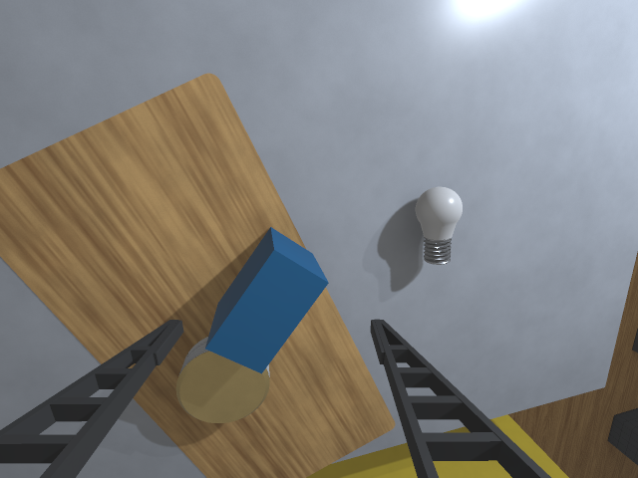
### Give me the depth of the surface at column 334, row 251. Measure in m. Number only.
0.293

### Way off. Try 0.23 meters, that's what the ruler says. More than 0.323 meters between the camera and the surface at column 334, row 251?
Nope.

